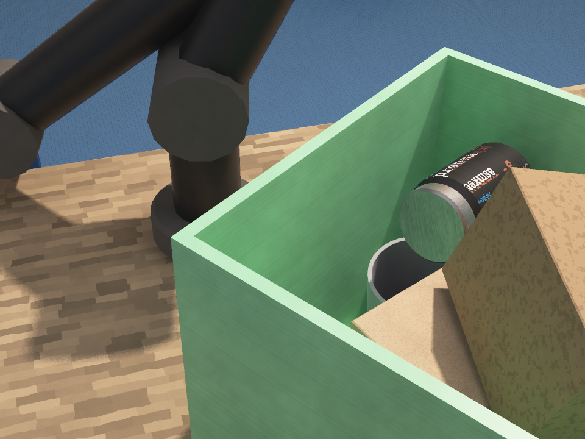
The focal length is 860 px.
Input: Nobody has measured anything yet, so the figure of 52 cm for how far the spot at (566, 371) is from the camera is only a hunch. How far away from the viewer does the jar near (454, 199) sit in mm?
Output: 577
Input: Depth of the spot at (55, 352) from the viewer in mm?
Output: 722
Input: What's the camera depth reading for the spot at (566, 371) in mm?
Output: 428
